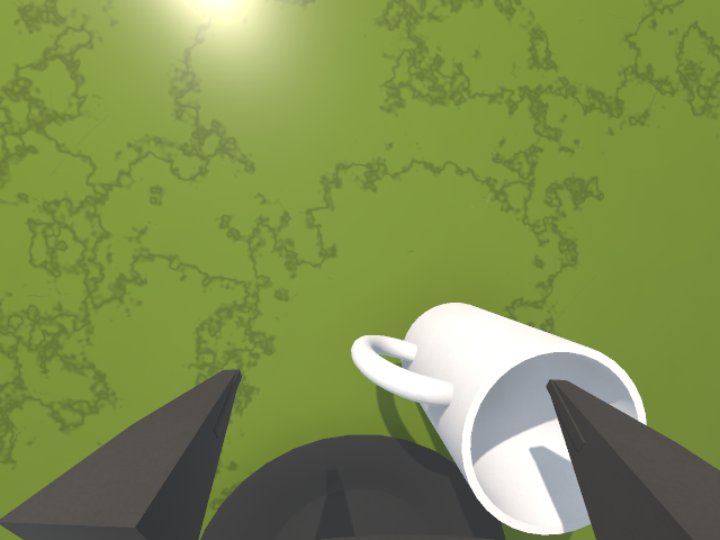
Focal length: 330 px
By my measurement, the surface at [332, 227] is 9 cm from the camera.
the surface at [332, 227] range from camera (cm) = 9
